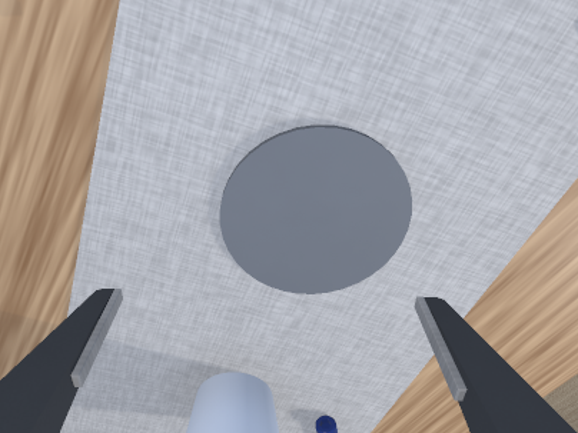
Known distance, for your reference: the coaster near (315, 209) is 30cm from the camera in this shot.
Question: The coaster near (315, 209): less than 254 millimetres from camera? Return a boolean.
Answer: False

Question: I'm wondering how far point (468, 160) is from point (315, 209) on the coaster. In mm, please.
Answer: It comes to 104 millimetres.

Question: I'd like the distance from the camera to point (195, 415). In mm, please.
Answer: Depth: 355 millimetres.

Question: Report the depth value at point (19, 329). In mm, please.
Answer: That's 346 millimetres.

